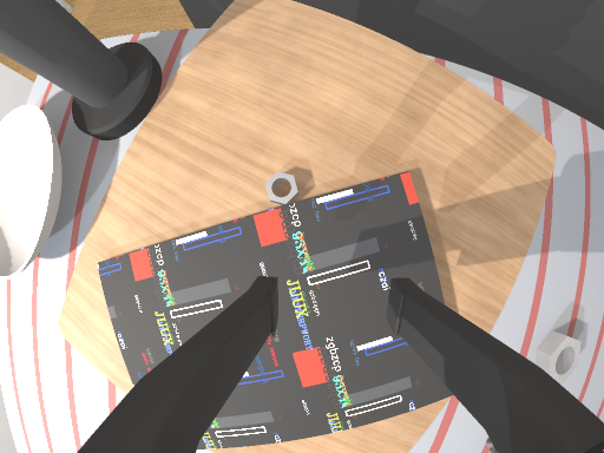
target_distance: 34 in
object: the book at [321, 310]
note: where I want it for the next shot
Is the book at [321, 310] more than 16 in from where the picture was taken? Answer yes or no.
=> No.
